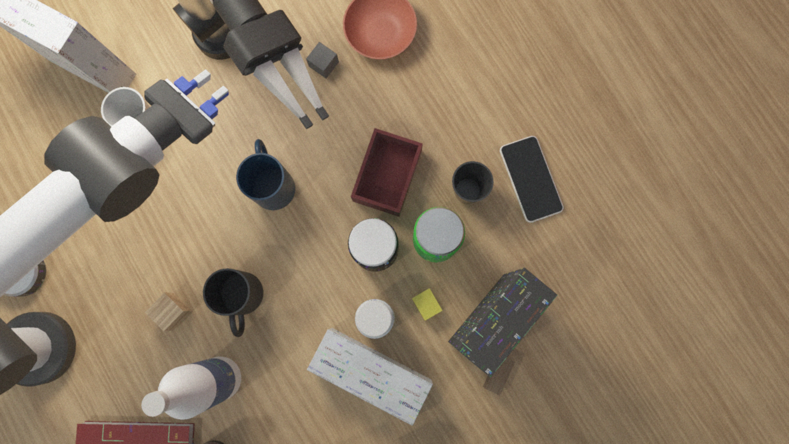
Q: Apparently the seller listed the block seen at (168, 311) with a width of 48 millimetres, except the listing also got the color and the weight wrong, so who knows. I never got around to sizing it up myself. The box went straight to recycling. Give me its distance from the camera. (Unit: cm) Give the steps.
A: Real size ≈ 5.5 cm
Edges: (156, 323), (180, 299)
Apparent size = √((180 - 156)² + (323 - 299)²) = 34 px
Focal length ≈ 640 px
Distance = focal length × real size / apparent size = 640 × 5.5 / 34 = 103.5 cm
